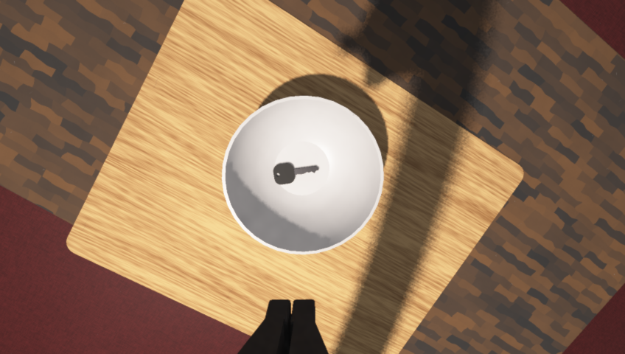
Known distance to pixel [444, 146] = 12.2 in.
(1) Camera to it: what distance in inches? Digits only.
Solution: 12.2
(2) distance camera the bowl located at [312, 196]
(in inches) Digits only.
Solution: 12.1
